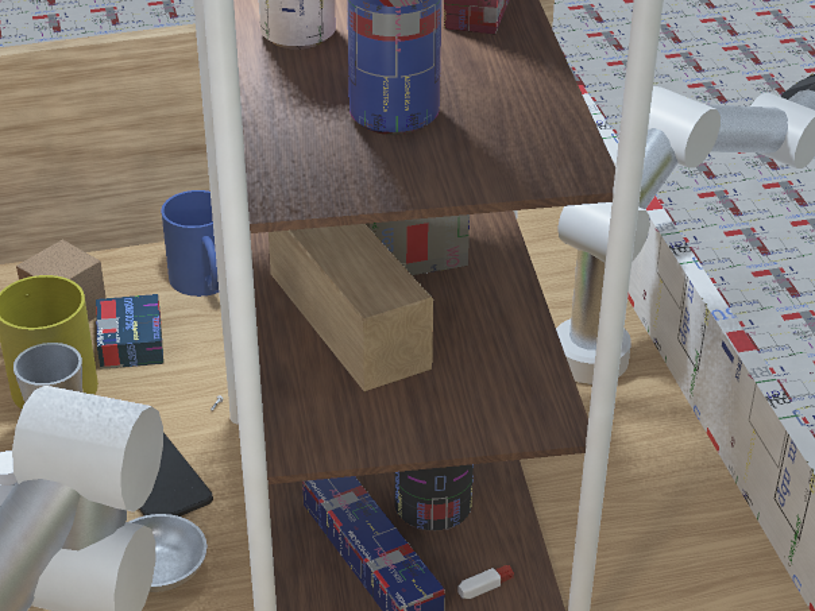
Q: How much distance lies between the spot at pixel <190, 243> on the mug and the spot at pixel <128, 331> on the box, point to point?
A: roughly 0.13 m
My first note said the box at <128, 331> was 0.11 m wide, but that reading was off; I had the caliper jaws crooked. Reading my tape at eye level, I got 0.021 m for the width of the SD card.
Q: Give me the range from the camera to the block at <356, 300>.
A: roughly 1.31 m
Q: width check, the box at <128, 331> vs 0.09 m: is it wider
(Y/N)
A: N
